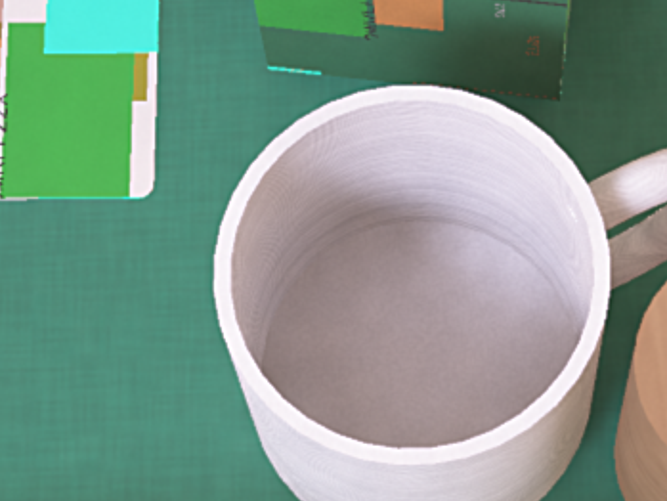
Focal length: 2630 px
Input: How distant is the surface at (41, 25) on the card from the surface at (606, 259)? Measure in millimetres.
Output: 168 mm.
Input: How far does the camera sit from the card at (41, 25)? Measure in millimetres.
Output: 607 mm.
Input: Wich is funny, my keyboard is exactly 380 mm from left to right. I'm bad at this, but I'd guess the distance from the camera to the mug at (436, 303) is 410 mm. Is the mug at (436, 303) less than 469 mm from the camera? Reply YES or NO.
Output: NO.
